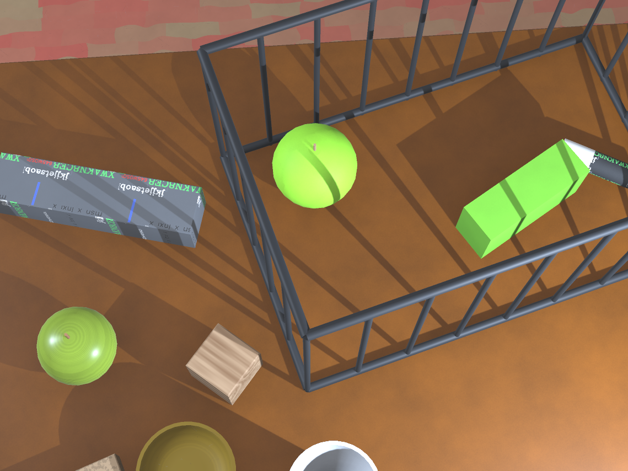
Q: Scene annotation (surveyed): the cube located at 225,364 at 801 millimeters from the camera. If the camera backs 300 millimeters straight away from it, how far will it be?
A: 1101 millimeters
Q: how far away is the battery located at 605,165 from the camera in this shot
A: 887 millimeters
